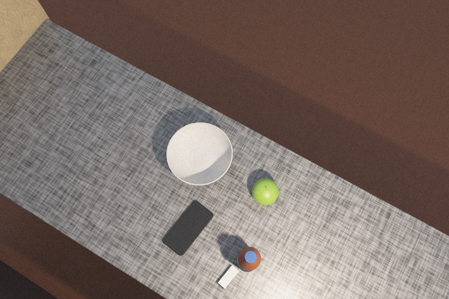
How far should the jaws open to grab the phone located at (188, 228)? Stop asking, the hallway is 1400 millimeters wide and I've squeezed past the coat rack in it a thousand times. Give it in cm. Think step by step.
Depth ≈ 123.3 cm
Opposite edges: (178, 220), (198, 236)
Size in pixels = √((198 - 178)² + (236 - 220)²) = 26 px
Focal length ≈ 420 px
True size = depth × size in pixels / focal length = 123.3 × 26 / 420 = 7.6 cm
